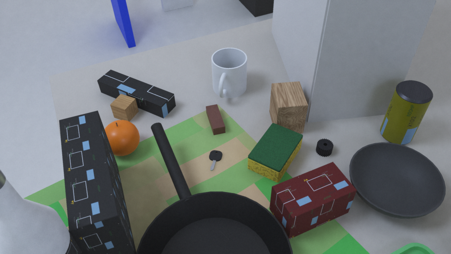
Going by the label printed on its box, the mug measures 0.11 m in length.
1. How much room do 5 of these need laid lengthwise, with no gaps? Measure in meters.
Going by the figure you gave, it's 0.55 metres.
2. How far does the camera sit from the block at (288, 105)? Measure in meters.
That's 0.711 metres.
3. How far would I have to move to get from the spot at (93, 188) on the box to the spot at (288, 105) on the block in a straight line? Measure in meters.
I get 0.374 metres.
